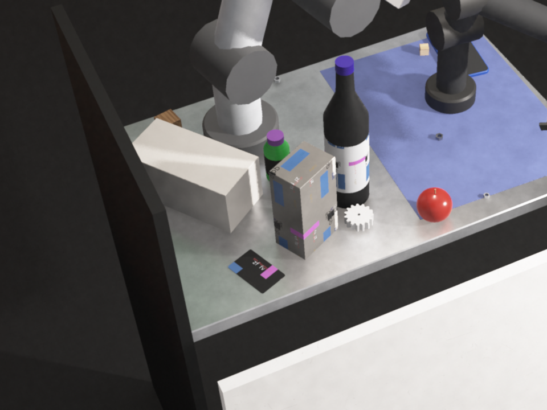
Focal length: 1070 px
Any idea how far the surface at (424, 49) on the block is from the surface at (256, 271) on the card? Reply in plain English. Approximately 0.64 metres.
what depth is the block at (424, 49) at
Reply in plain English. 2.14 metres, roughly.
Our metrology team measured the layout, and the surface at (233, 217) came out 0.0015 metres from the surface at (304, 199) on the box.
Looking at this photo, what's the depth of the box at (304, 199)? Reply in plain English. Roughly 1.71 metres.
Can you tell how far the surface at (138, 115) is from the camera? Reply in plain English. Roughly 3.39 metres from the viewpoint.
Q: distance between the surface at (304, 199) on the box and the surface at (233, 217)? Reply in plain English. I think there's been a mix-up: it looks like 0.19 metres, not 0.0015 metres.
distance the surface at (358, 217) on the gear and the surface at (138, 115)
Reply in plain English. Approximately 1.68 metres.
